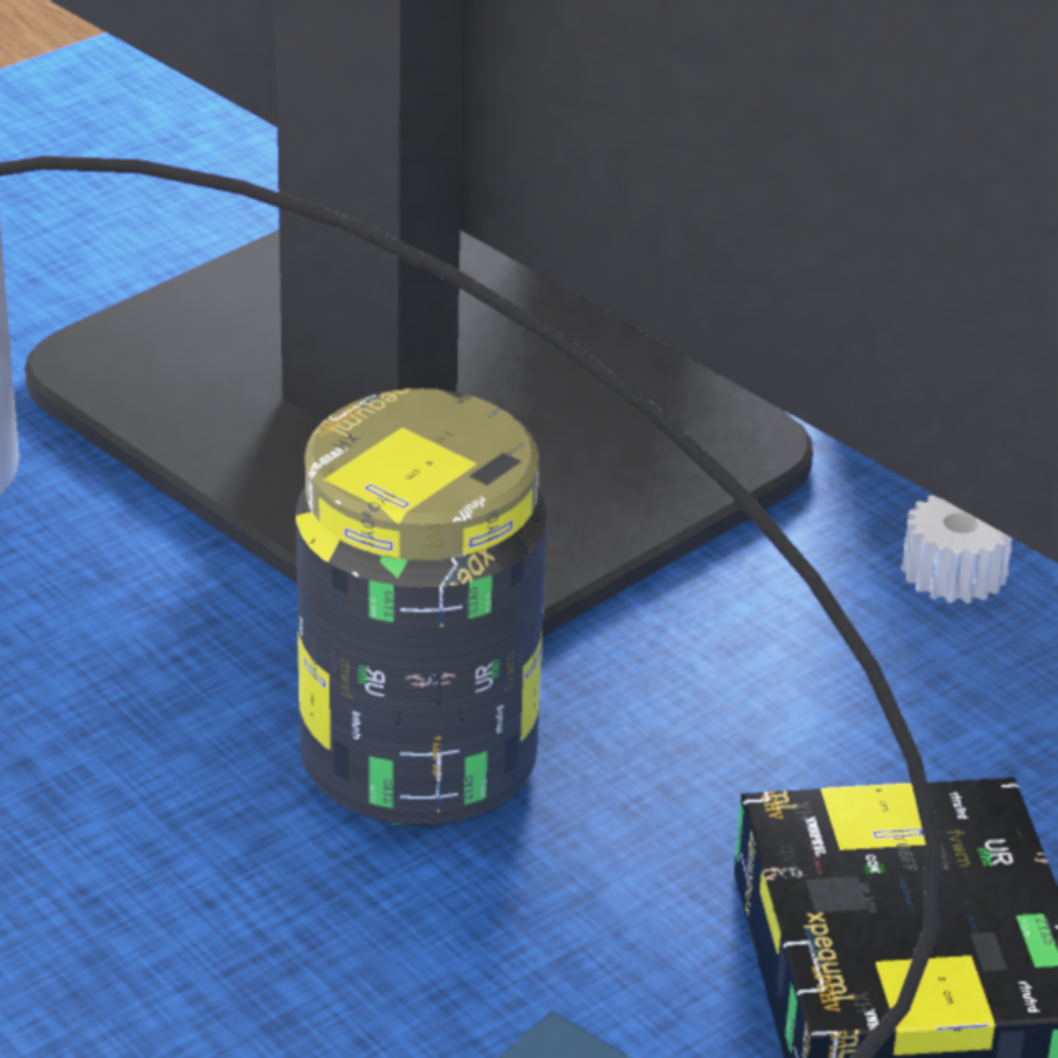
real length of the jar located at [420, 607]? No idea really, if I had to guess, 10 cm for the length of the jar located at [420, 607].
11.8 cm.
